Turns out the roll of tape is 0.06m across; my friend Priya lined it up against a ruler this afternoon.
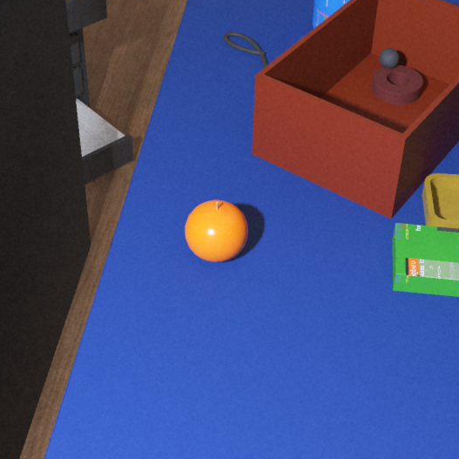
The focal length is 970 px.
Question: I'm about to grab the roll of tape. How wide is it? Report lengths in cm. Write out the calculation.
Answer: Actual size = 6.0 cm (given)
No estimate is needed, so the answer is 6.0 cm.
